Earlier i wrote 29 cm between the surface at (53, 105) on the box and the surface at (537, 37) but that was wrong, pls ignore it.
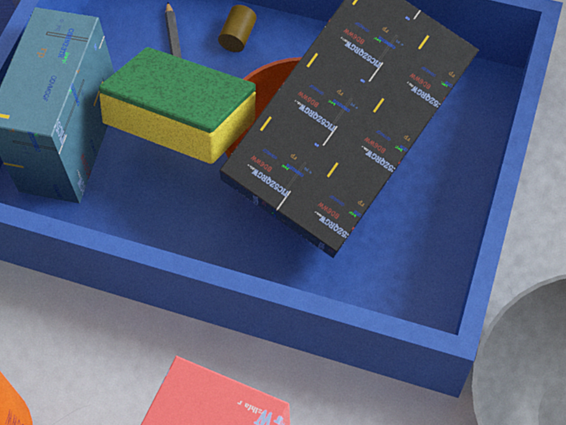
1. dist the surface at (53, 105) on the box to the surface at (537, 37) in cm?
35.8 cm.
